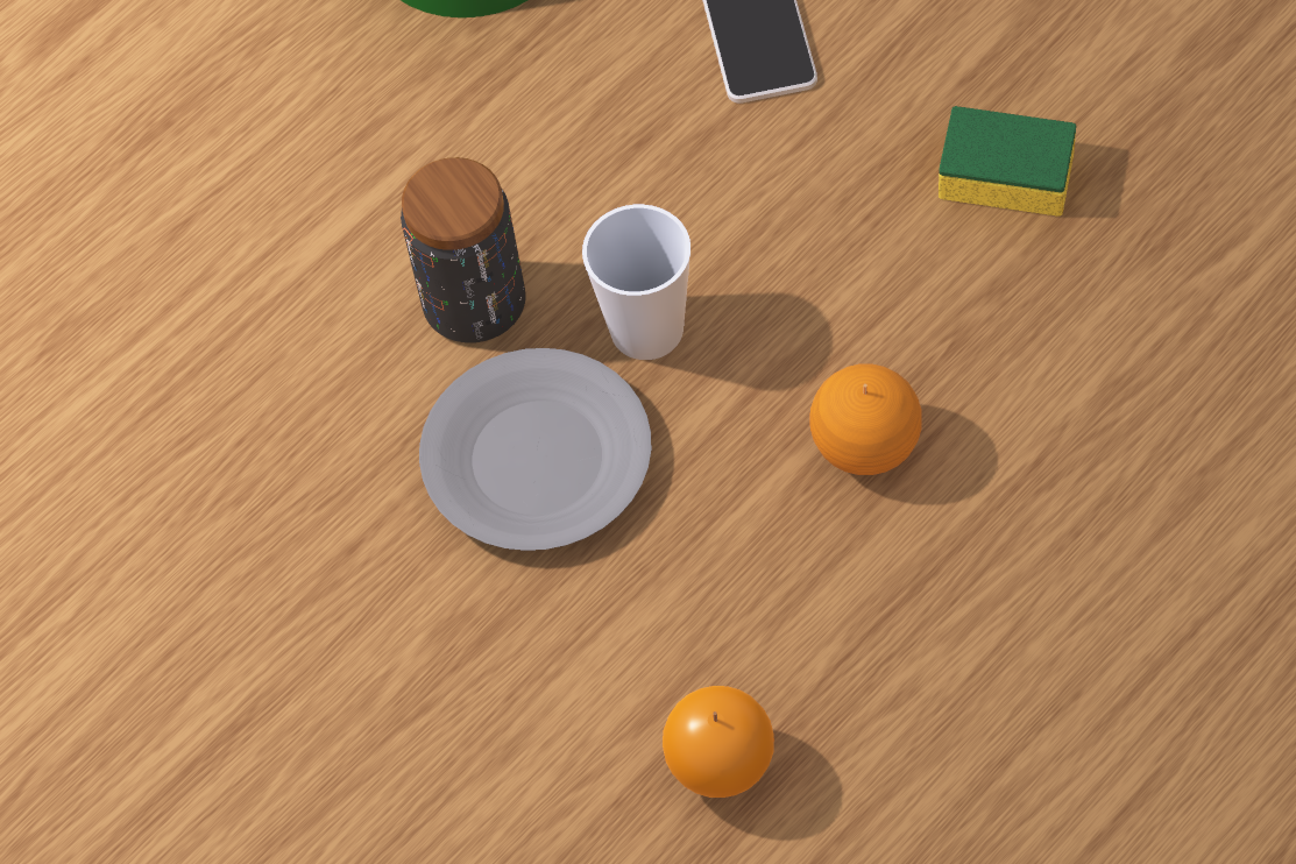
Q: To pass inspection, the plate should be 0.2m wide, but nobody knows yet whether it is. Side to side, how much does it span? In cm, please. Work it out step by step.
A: Depth ~ 218.9 cm
Edges: (419, 449), (650, 449)
Size in pixels = 650 - 419 = 231 px
Focal length ~ 3120 px
Real size = depth * size in pixels / focal length = 218.9 * 231 / 3120 = 16.2 cm
